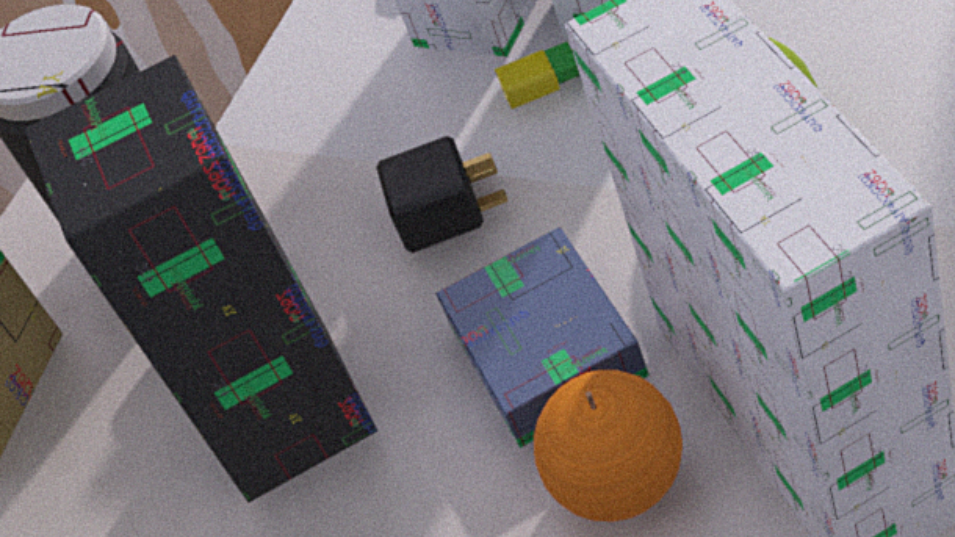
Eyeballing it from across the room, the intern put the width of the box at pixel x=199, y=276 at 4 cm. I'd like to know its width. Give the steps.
Distance ~ 67.9 cm
Edge pixels: (123, 322), (275, 238)
Apparent size = sqrt((275 - 123)**2 + (322 - 238)**2) = 174 px
Focal length ~ 1660 px
True size = distance * apparent size / focal length = 67.9 * 174 / 1660 = 7.1 cm
